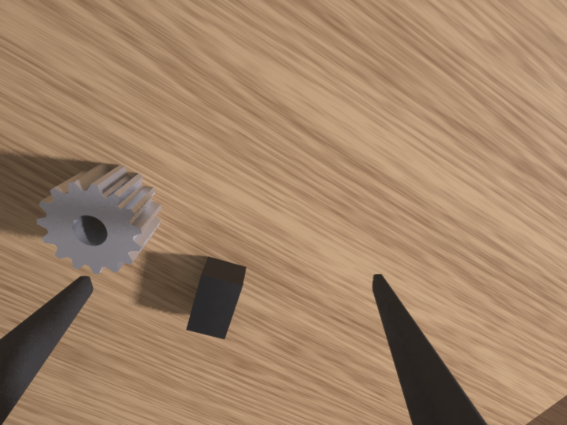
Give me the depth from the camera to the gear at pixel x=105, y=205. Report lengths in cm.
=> about 12.6cm
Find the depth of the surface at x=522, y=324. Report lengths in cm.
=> about 17.7cm
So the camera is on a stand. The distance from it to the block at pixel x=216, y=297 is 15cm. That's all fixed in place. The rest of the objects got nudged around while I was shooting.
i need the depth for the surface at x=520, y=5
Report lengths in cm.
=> about 11.7cm
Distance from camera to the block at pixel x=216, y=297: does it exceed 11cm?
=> yep
